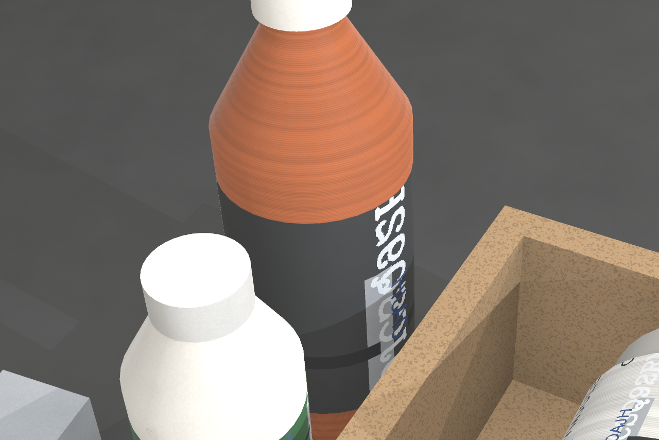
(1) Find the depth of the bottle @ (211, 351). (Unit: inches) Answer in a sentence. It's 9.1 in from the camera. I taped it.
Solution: The camera sees the bottle @ (211, 351) at a depth of 9.1 in.
